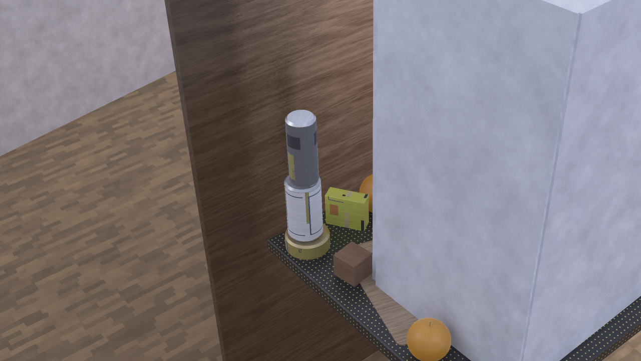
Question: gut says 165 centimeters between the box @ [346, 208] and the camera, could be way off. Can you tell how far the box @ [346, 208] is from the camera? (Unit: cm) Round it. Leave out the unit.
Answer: 155

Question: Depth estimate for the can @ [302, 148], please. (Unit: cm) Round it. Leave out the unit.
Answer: 137

